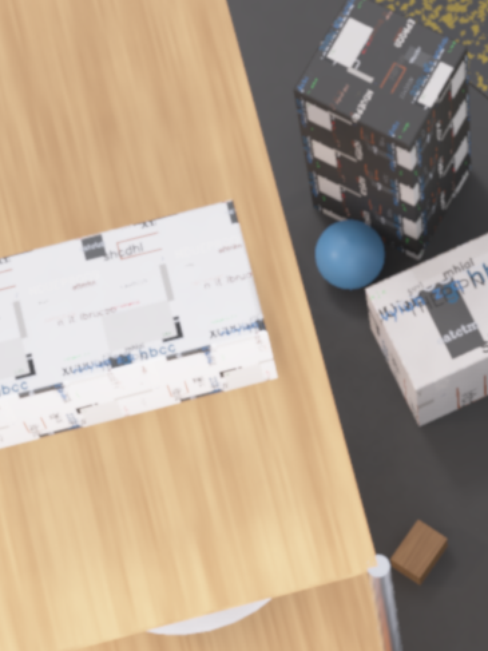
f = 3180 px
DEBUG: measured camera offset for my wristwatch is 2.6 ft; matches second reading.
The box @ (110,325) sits 4.5 ft from the camera.
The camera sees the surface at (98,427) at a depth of 4.6 ft.
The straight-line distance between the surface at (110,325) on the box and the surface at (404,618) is 2 ft.
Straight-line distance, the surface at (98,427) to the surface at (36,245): 0.3 ft.
